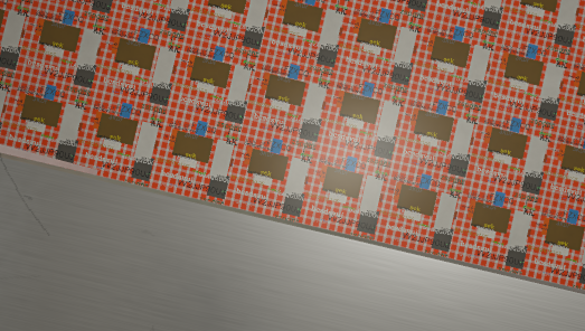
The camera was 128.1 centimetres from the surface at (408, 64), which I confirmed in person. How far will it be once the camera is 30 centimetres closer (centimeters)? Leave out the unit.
98.1

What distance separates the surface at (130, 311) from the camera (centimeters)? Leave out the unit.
18.3

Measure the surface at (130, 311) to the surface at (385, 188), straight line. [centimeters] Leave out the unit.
110.3

